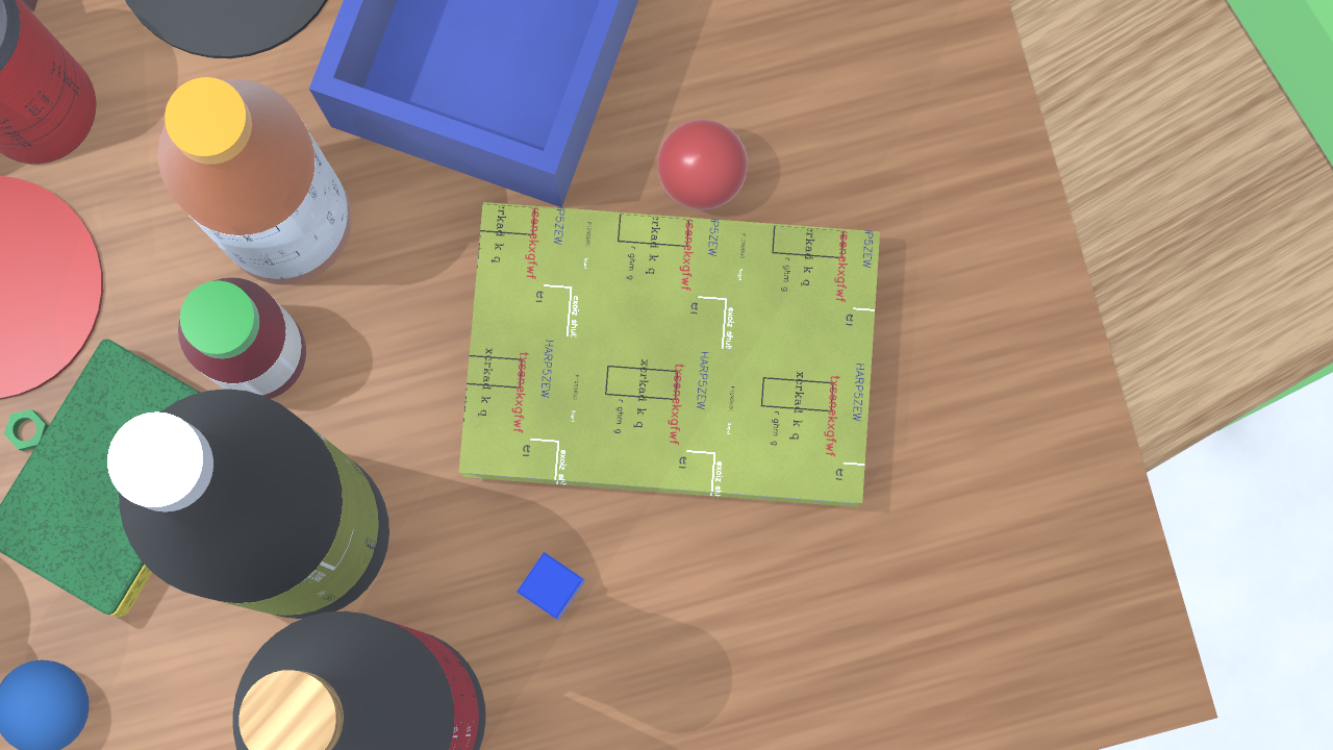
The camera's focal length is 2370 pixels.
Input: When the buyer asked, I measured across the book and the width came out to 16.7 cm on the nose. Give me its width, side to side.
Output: 16.7 cm
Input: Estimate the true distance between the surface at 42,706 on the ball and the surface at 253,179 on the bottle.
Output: 34.6 cm
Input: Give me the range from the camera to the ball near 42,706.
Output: 136.5 cm
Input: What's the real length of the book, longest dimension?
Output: 24 cm
